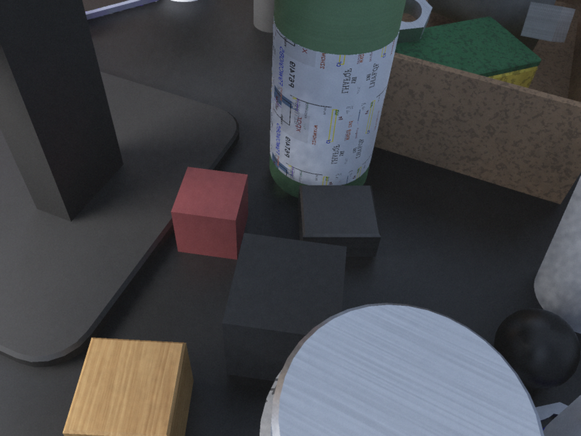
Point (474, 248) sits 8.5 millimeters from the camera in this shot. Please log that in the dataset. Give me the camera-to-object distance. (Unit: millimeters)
I think there's been a mix-up: it looks like 340 millimeters, not 8.5 millimeters.
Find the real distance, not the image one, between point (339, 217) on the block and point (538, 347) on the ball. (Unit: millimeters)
around 126 millimeters
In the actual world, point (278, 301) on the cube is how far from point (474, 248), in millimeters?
around 153 millimeters
